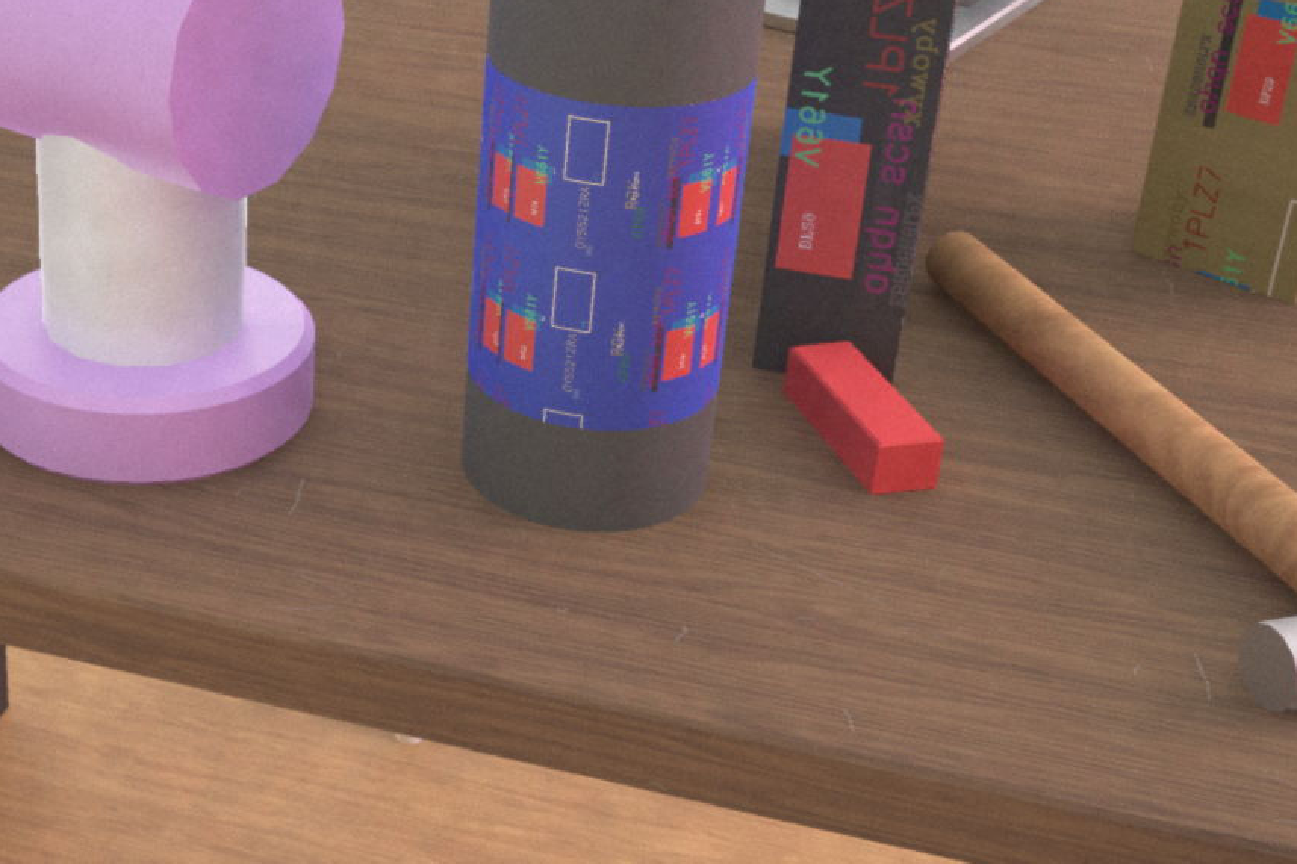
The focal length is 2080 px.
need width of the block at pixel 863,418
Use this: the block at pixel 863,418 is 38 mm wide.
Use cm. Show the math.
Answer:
Real span ≈ 3.8 cm (as stated)
So the width is 3.8 cm.
